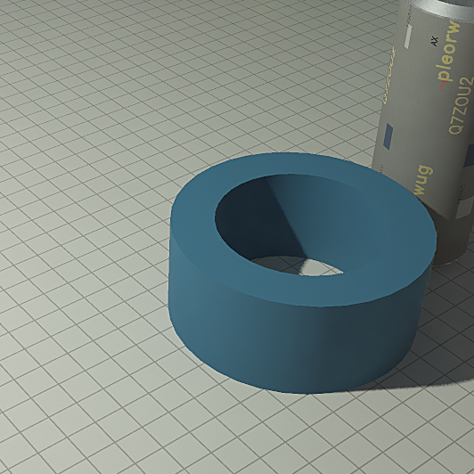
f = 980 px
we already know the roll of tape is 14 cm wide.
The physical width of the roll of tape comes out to 14 cm.
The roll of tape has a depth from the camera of 49 cm.
